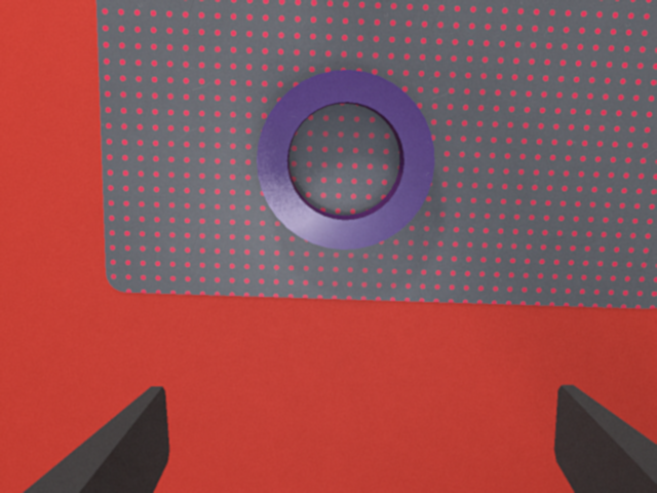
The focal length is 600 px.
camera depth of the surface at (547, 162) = 41 centimeters
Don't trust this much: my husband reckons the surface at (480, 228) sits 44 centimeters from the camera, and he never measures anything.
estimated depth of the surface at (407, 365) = 44 centimeters
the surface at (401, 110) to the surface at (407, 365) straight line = 18 centimeters
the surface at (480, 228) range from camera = 42 centimeters
